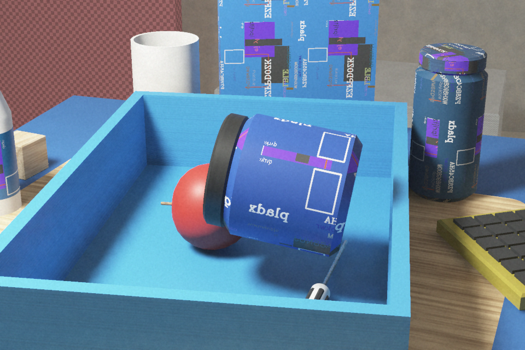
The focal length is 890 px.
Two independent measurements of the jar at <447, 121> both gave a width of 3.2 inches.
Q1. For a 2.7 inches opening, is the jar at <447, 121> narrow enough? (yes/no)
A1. No

